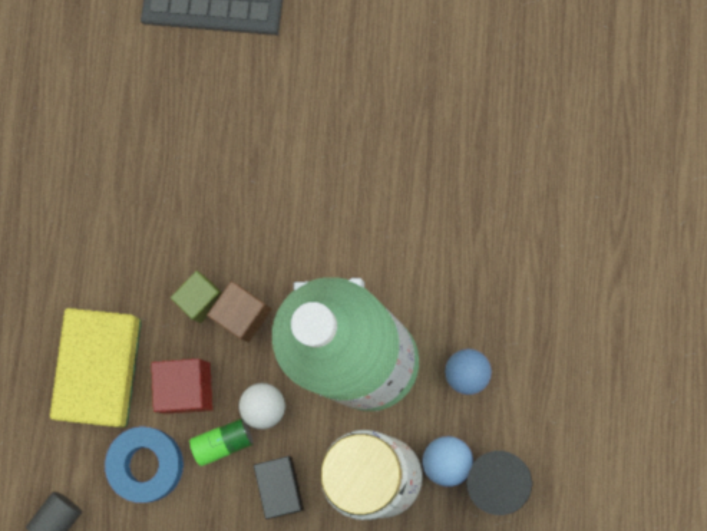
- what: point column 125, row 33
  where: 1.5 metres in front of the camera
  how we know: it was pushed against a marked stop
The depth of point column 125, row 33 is 1.5 metres.
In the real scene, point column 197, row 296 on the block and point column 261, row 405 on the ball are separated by 0.11 metres, point to point.
